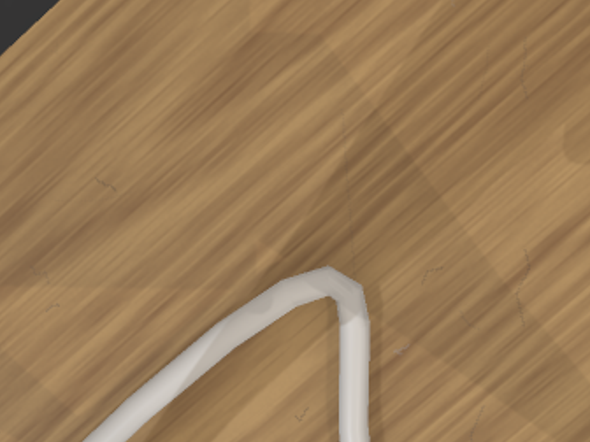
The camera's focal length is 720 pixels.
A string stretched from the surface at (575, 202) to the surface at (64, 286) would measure 89 millimetres.
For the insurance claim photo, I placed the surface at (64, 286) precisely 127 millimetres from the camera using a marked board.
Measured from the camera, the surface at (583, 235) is 120 millimetres away.
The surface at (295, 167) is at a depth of 123 millimetres.
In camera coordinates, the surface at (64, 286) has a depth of 127 millimetres.
